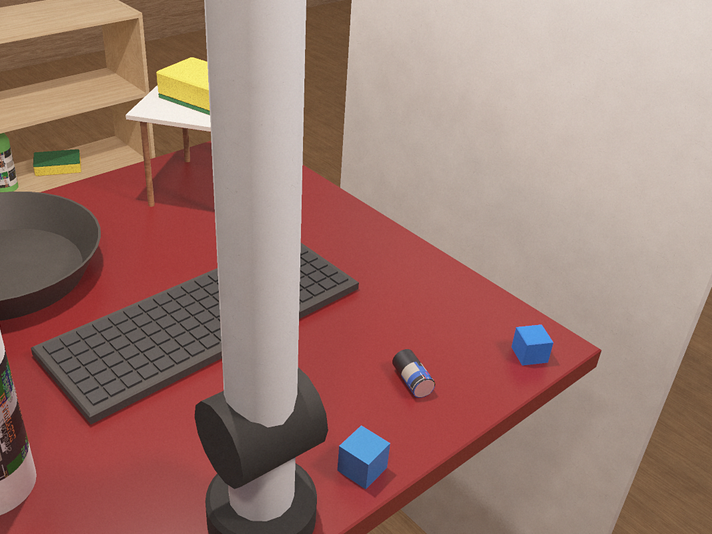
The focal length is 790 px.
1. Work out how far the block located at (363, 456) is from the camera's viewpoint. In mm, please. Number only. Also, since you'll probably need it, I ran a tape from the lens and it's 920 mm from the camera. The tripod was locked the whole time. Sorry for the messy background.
920
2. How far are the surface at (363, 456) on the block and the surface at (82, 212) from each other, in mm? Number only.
671
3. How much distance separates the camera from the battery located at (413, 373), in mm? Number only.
1061
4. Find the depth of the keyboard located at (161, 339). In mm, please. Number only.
1097
